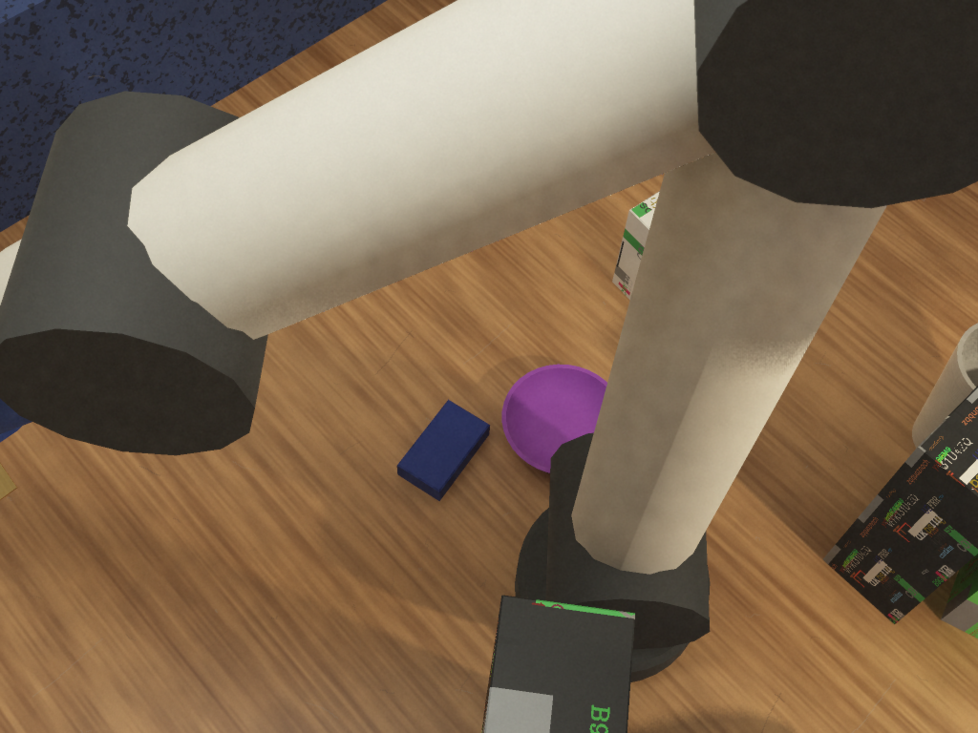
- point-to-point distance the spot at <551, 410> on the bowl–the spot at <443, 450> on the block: 0.085m.
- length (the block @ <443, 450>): 0.063m.
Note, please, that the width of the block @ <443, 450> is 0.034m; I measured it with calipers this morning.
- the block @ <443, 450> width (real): 0.034m.
